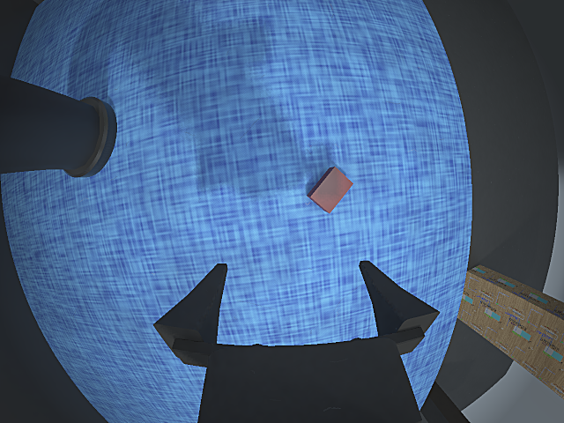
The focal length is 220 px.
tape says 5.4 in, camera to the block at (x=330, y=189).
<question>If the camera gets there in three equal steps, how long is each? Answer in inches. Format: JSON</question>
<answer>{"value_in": 1.8}</answer>
